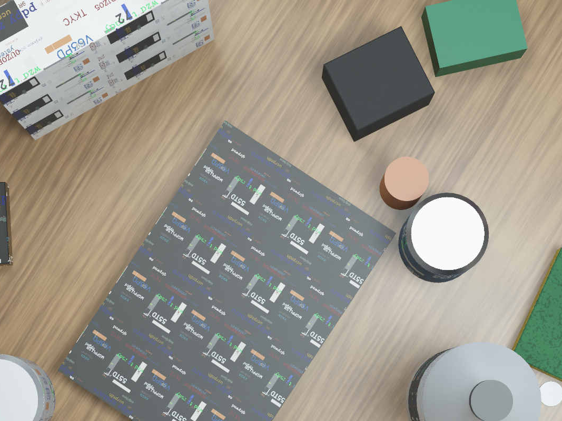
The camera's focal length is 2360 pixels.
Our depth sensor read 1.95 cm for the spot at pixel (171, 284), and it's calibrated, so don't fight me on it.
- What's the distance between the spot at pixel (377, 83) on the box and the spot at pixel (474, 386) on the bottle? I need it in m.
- 0.33 m.
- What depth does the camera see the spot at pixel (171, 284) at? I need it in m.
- 1.95 cm can't be right. It looks like about 1.95 m.
